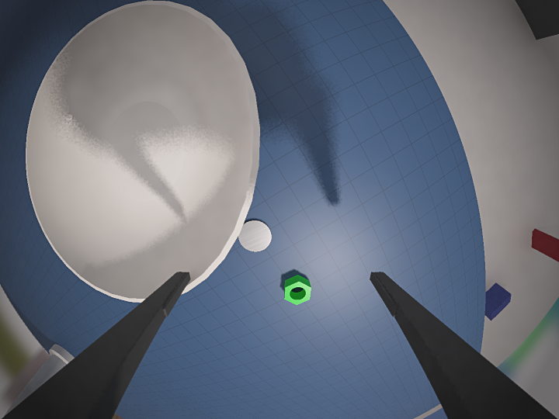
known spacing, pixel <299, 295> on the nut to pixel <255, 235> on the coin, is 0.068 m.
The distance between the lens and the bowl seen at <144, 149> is 0.158 m.
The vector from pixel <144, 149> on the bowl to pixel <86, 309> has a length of 0.249 m.
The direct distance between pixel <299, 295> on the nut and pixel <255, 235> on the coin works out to 0.068 m.
